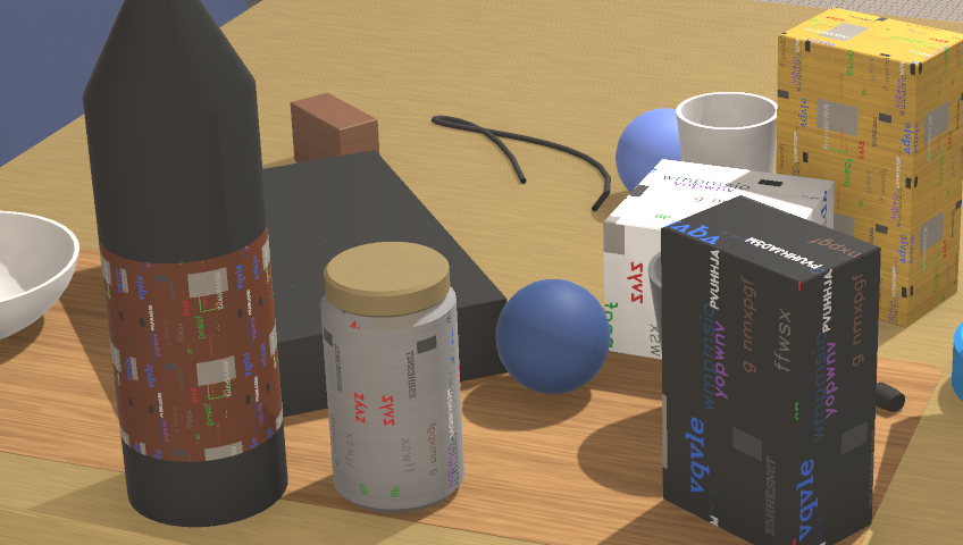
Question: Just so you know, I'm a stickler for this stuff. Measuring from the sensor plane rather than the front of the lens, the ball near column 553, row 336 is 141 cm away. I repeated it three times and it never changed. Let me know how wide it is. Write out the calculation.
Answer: Distance ≈ 141.0 cm, as given
Opposite edges: (496, 336), (610, 336)
Apparent size = 610 - 496 = 114 px
Focal length ≈ 2460 px
Physical size = distance × apparent size / focal length = 141.0 × 114 / 2460 = 6.5 cm
